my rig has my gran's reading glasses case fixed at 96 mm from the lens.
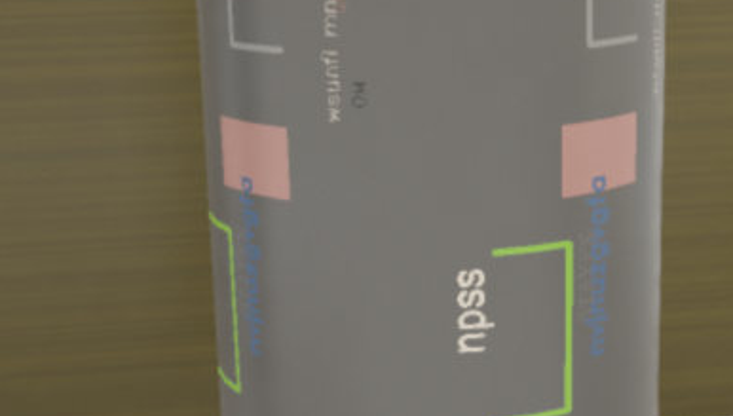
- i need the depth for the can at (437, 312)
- ~206 mm
